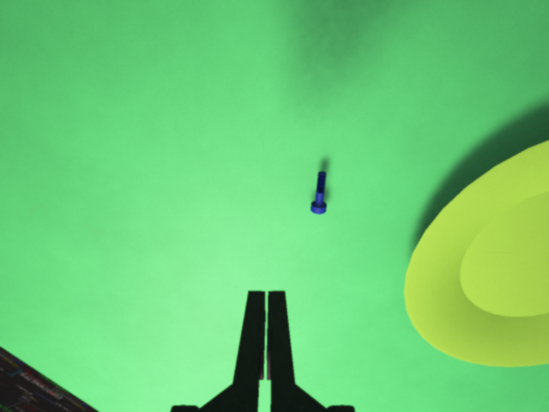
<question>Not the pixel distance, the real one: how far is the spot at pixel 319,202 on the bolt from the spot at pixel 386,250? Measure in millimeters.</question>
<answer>approx 63mm</answer>
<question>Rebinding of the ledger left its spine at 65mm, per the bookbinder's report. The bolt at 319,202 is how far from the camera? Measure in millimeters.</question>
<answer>Close to 193mm.</answer>
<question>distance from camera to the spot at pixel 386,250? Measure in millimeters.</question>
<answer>About 218mm.</answer>
